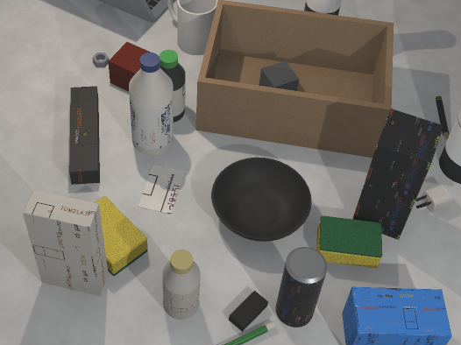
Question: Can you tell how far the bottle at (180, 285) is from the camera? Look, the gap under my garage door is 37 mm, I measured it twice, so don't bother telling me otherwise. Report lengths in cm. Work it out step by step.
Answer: Real size: about 4.7 cm
Edge pixels: (163, 284), (199, 284)
Size in pixels = 199 - 163 = 36 px
Focal length: about 760 px
Depth = focal length * real size / size in pixels = 760 * 4.7 / 36 = 99.2 cm
